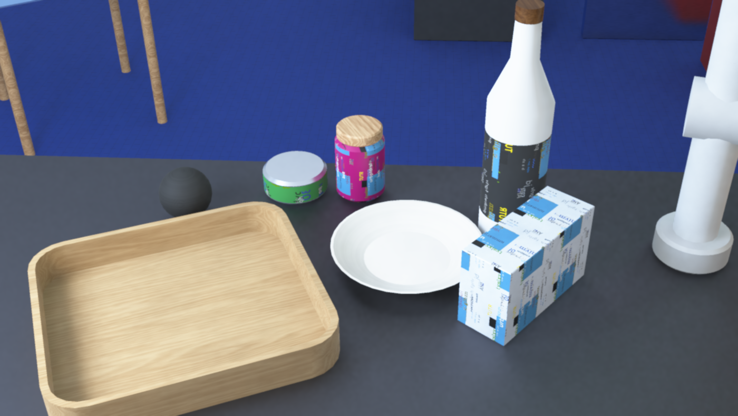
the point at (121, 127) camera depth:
262.5cm.
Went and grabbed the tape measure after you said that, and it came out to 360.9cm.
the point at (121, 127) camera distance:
360.9cm.
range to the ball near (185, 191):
153.3cm.
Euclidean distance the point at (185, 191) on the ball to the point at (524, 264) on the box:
60.3cm.
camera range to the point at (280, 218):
149.5cm.
